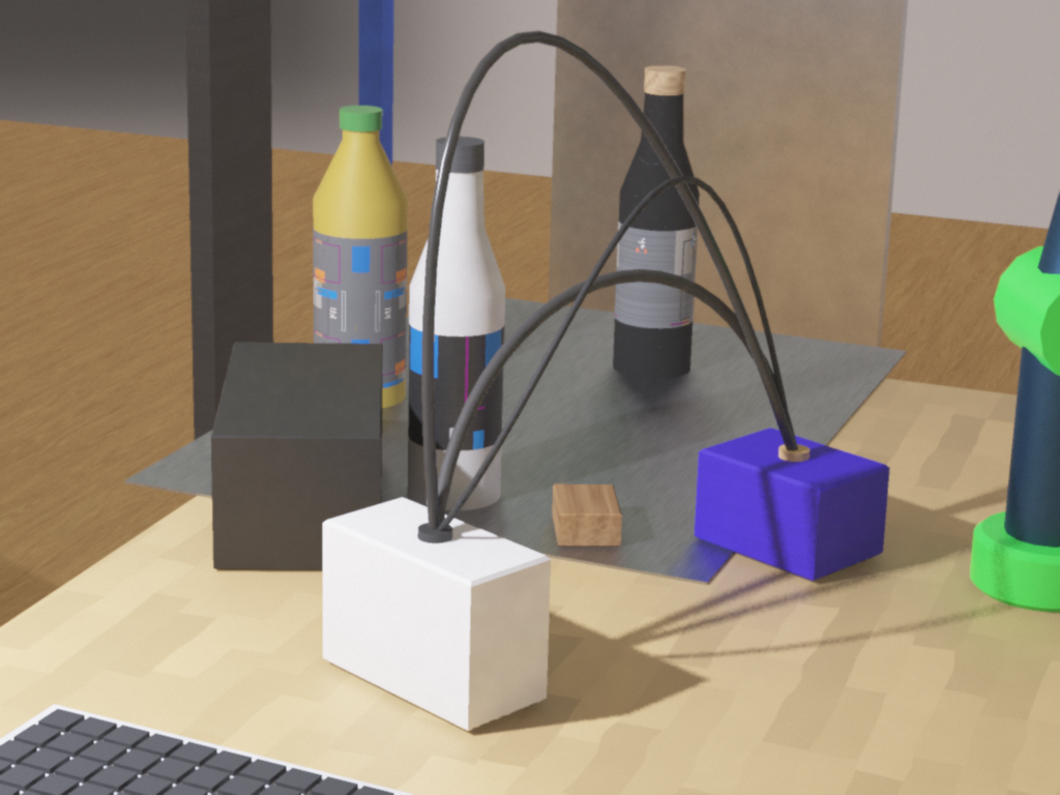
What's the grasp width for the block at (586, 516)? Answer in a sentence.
The true width of the block at (586, 516) is 0.04 m.

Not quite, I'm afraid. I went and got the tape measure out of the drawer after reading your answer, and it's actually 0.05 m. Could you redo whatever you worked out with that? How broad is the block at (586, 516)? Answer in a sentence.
The physical width of the block at (586, 516) comes out to 0.05 m.

